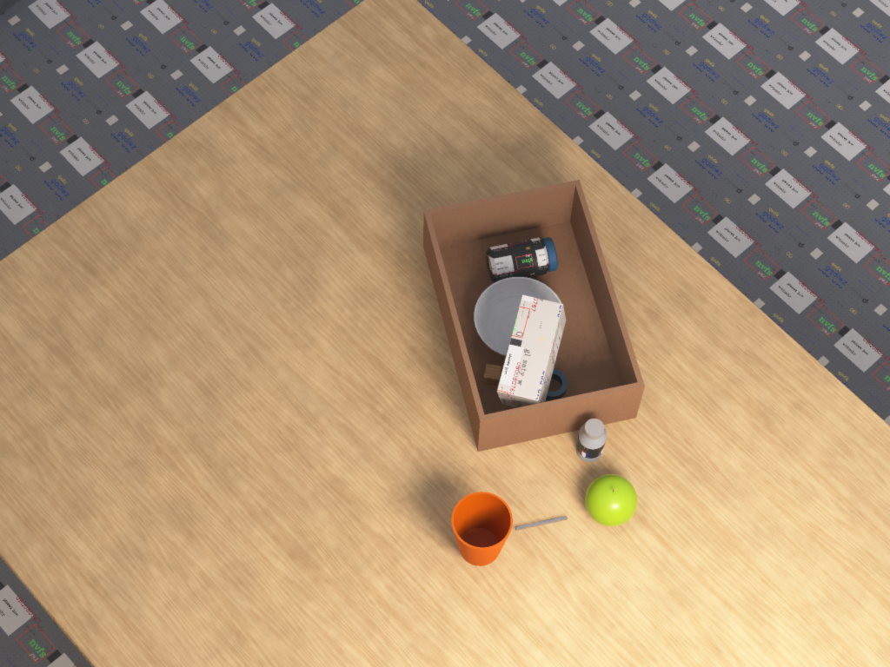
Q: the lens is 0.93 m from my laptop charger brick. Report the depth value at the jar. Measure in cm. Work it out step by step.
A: Physical size ~ 11.3 cm
Endpoints: (488, 266), (555, 253)
Size in pixels = sqrt((555 - 488)**2 + (266 - 253)**2) = 68 px
Focal length ~ 1740 px
Distance from the camera = focal length * physical size / size in pixels = 1740 * 11.3 / 68 = 289.1 cm
